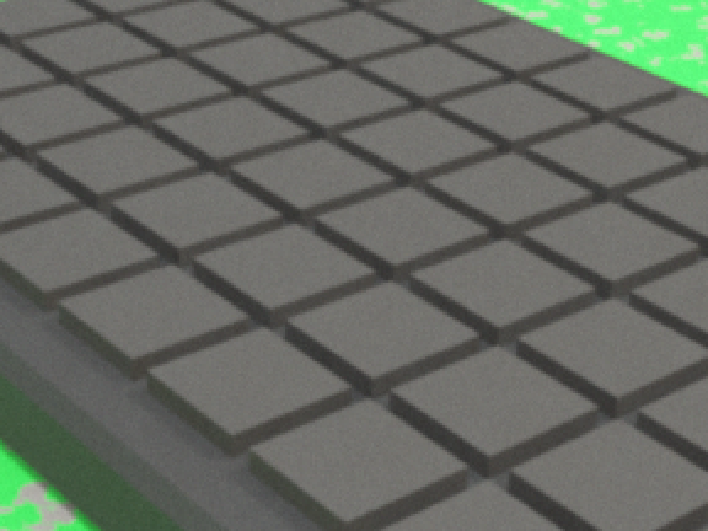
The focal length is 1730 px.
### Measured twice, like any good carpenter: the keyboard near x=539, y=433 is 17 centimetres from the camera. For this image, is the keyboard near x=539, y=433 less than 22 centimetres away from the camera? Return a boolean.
True

